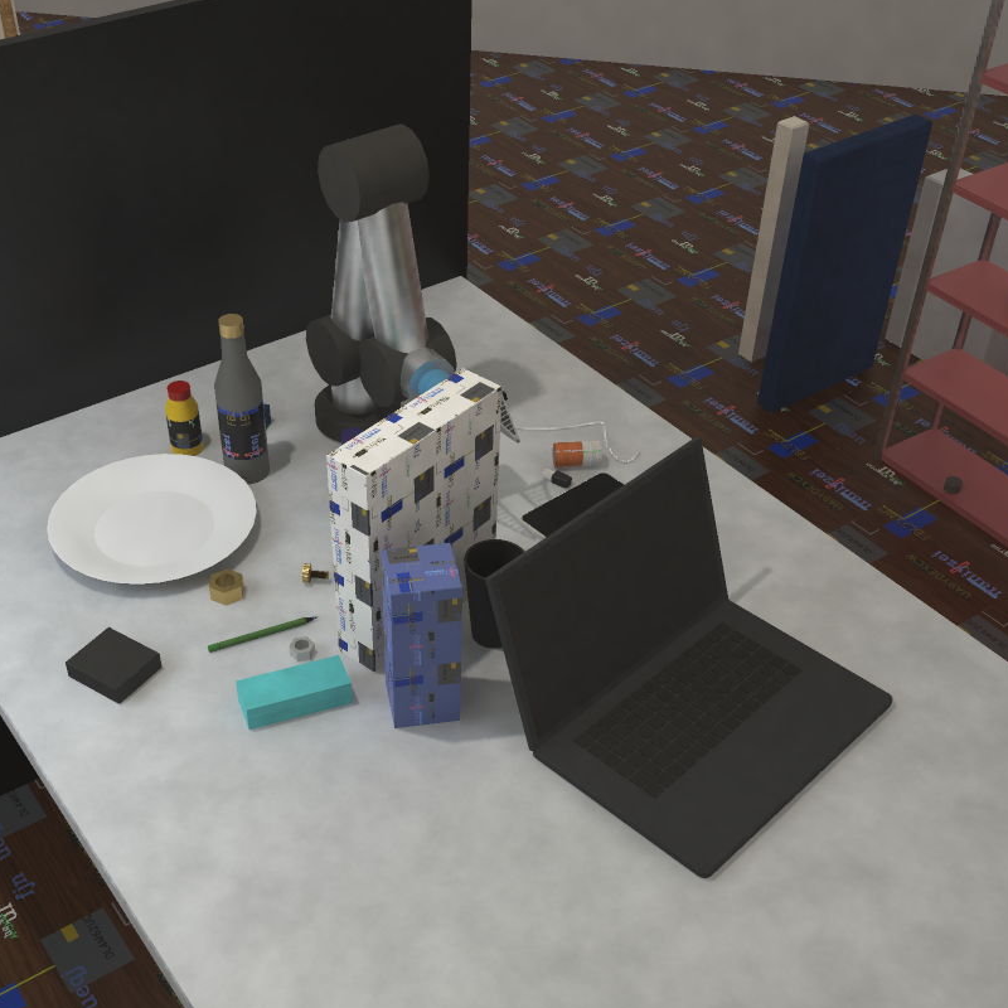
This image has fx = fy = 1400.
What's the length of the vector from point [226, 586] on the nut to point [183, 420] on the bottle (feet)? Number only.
0.9
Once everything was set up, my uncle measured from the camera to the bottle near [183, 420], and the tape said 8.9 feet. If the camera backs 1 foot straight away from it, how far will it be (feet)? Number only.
9.9
